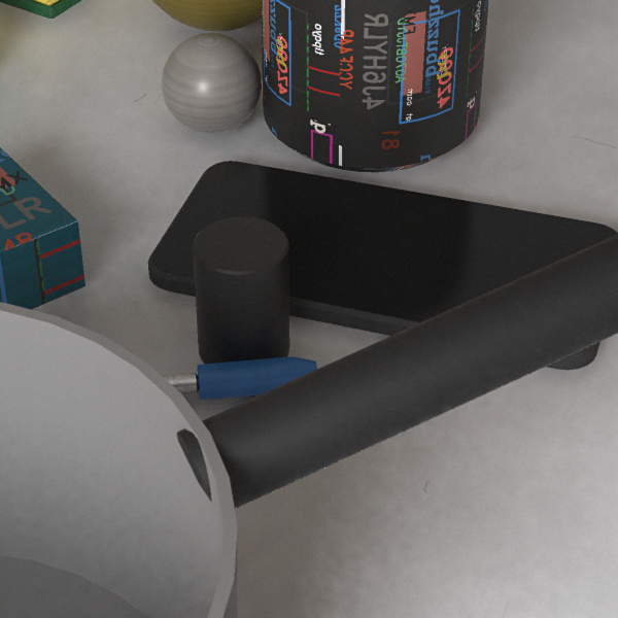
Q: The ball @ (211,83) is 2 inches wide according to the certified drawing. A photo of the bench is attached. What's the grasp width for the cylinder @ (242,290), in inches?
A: Edge to edge, the cylinder @ (242,290) spans 1.5 inches.
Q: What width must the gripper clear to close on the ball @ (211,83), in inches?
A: Edge to edge, the ball @ (211,83) spans 2 inches.
